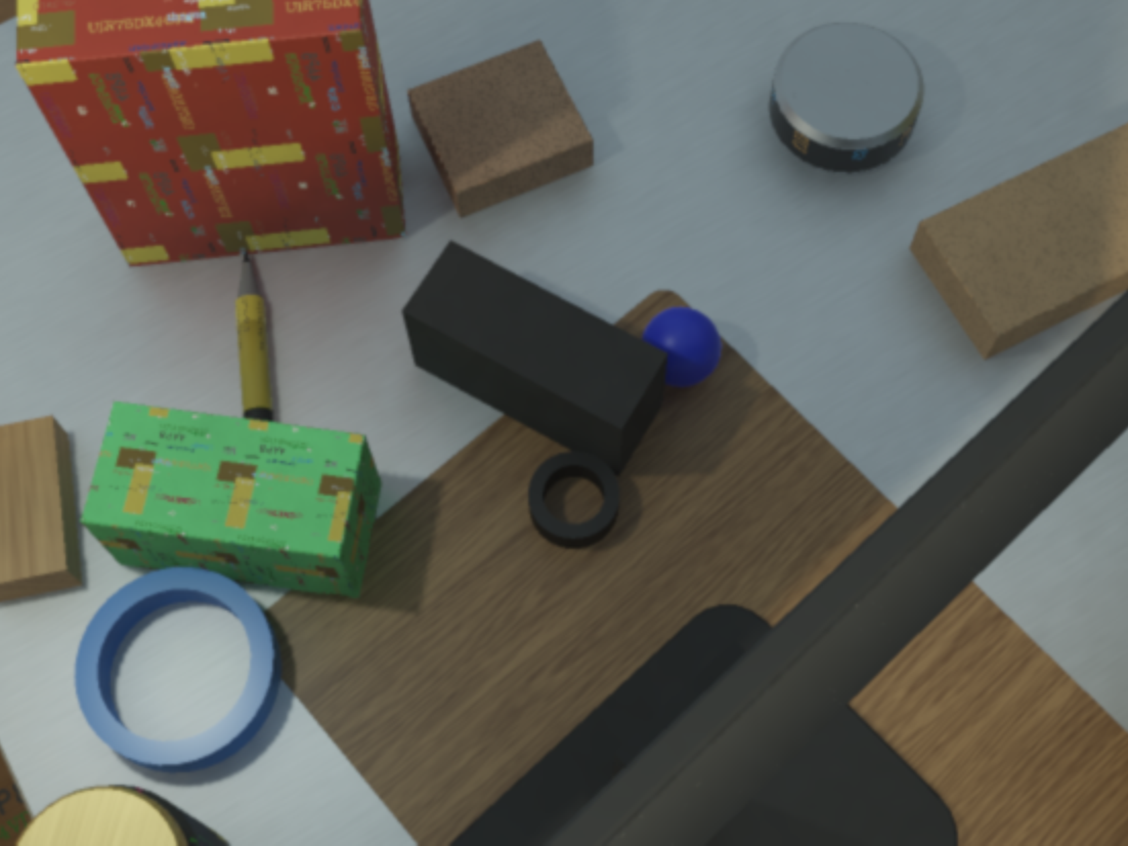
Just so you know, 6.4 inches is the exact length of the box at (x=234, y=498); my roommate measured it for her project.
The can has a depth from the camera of 42.2 inches.
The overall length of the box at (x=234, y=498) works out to 6.4 inches.
